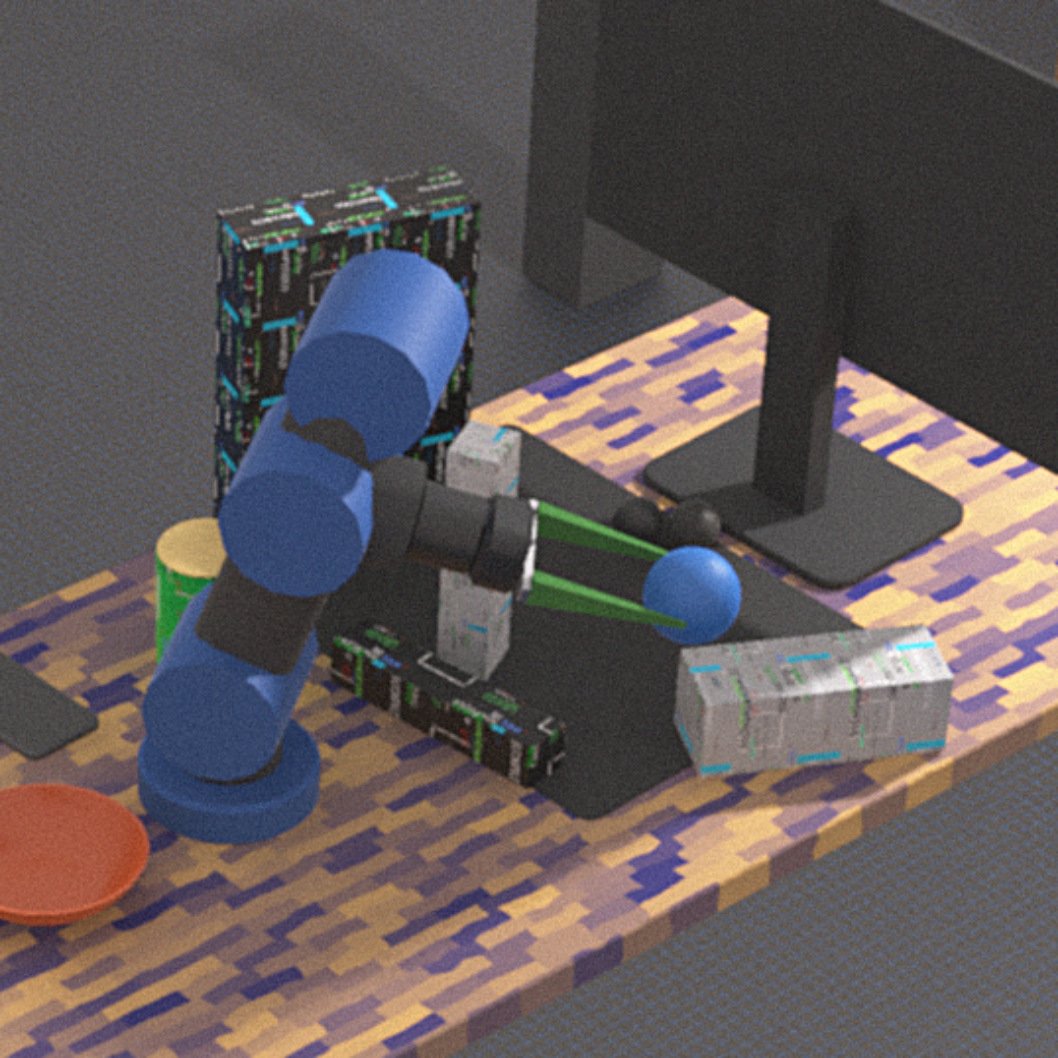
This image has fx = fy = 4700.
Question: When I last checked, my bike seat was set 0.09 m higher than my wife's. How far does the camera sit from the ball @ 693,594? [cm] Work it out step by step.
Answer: True size ≈ 5.9 cm
Edges: (656, 611), (735, 577)
Apparent size = sqrt((735 - 656)^2 + (611 - 577)^2) = 86 px
Depth = focal length * true size / apparent size = 4700 * 5.9 / 86 = 322.4 cm
